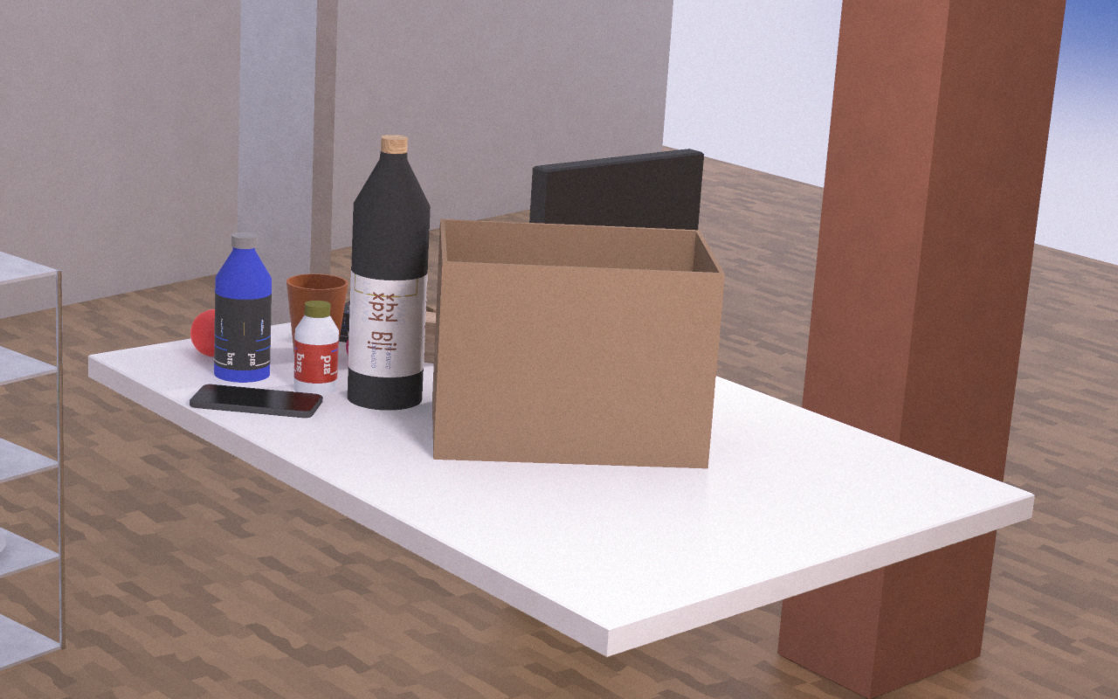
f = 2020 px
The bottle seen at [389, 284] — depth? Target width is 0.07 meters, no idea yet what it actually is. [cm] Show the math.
True size ~ 8.6 cm
Opposite edges: (351, 271), (427, 273)
Size in the image = sqrt((427 - 351)**2 + (273 - 271)**2) = 76 px
Depth = focal length * true size / size in the image = 2020 * 8.6 / 76 = 228.6 cm
